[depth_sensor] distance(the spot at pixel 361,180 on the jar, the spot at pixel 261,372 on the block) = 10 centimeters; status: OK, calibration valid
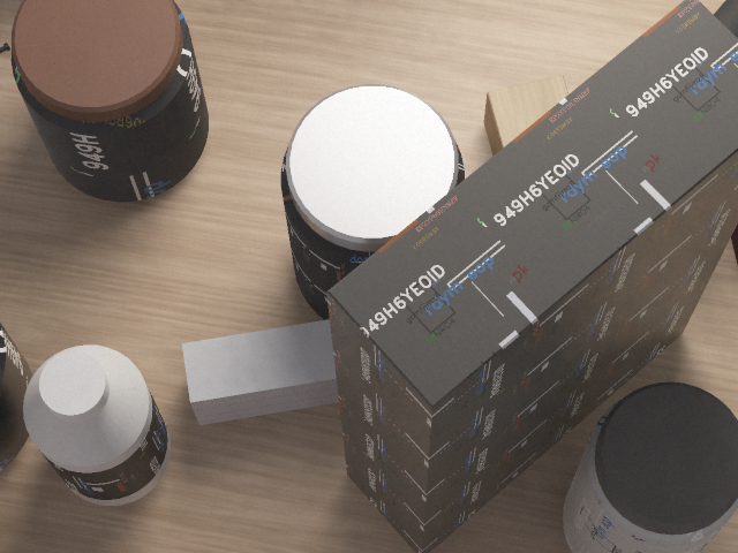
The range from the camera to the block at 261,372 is 72.6 centimeters.
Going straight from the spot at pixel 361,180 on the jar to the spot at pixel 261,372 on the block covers 10 centimeters.
